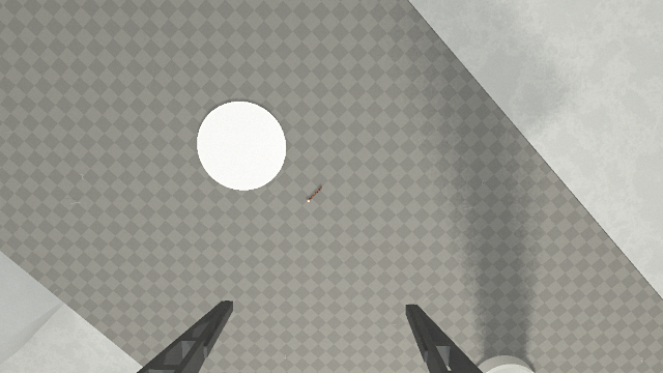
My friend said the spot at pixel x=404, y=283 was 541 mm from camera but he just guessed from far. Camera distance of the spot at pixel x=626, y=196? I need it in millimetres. 1299 mm.
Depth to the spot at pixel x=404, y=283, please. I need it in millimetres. 458 mm.
